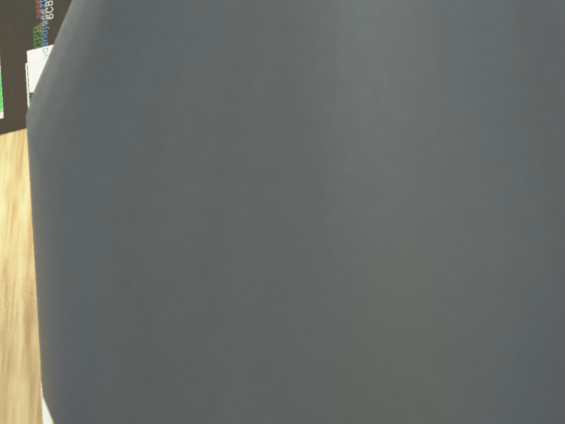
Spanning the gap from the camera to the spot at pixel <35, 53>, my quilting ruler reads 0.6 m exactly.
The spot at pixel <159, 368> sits 0.192 m from the camera.
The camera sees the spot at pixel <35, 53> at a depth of 0.6 m.
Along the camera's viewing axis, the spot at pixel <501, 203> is 0.181 m out.
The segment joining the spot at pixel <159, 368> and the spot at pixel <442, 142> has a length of 0.04 m.
